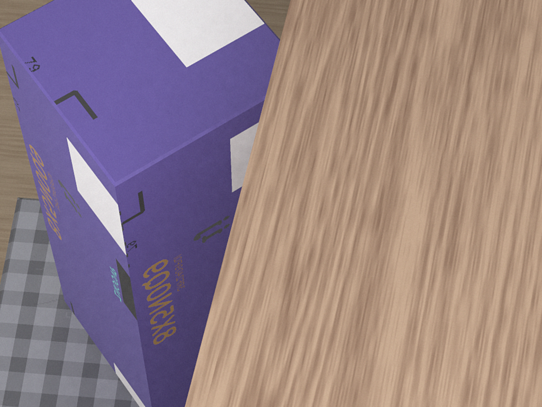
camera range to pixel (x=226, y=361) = 310 millimetres
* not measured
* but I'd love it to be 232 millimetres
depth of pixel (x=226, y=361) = 310 millimetres
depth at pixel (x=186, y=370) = 582 millimetres
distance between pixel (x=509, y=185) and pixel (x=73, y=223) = 233 millimetres
